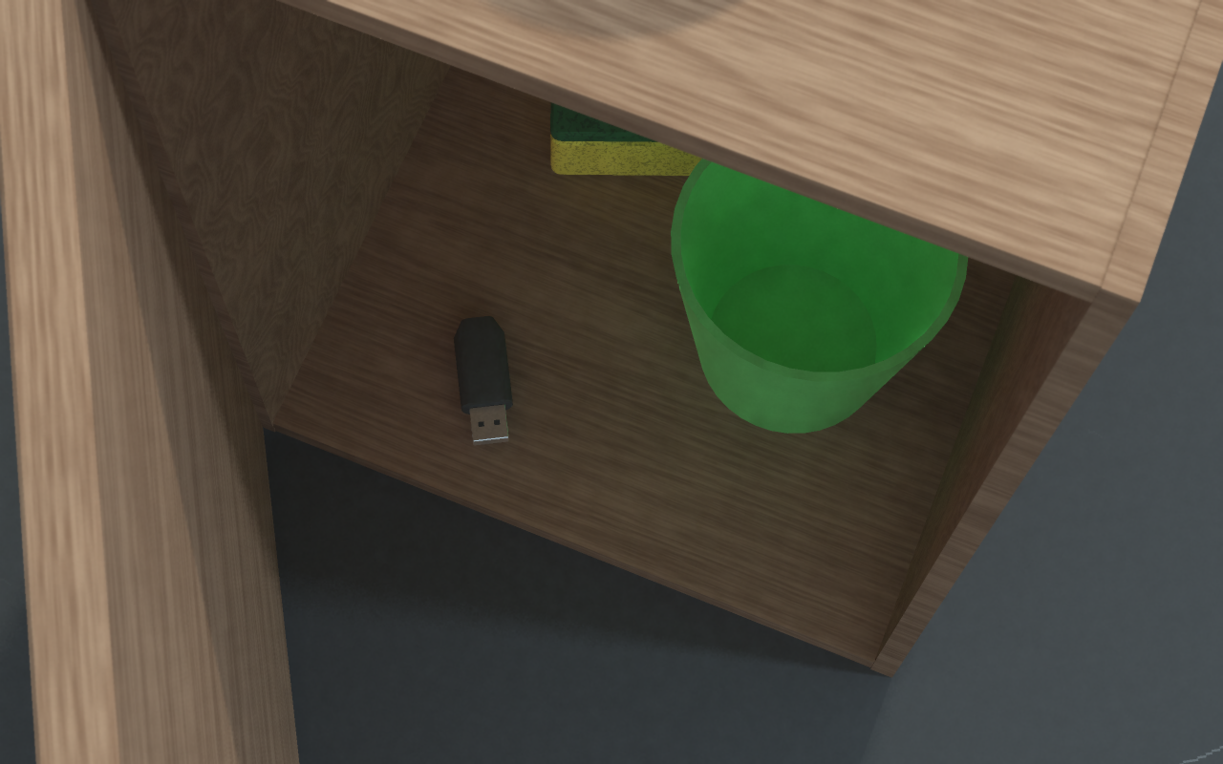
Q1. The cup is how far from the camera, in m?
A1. 0.709 meters

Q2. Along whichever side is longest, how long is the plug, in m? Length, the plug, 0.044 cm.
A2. That 0.044 cm doesn't fit this picture. I'd estimate 0.044 meters.

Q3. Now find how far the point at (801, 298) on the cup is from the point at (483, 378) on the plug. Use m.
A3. 0.113 meters

